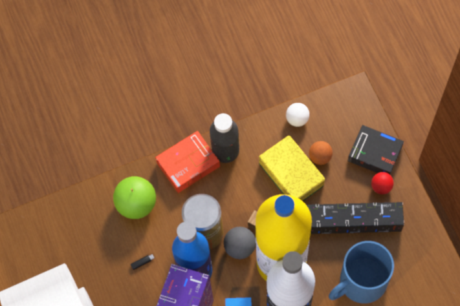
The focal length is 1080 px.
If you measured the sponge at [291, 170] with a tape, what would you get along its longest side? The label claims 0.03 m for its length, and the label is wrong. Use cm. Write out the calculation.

Depth ~ 193.4 cm
Edge pixels: (272, 147), (311, 194)
Apparent size = sqrt((311 - 272)**2 + (194 - 147)**2) = 61 px
Actual size = depth * apparent size / focal length = 193.4 * 61 / 1080 = 10.9 cm
